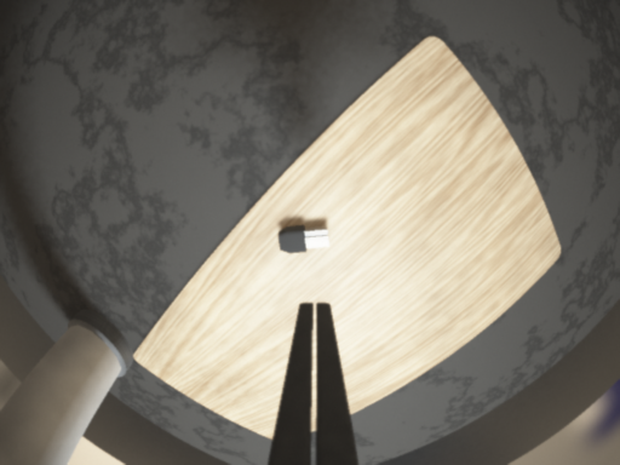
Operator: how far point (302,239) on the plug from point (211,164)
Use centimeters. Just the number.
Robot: 7.9
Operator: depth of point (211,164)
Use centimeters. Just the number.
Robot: 17.2
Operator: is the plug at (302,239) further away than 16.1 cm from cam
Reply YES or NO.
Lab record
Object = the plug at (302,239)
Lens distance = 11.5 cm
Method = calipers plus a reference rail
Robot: NO
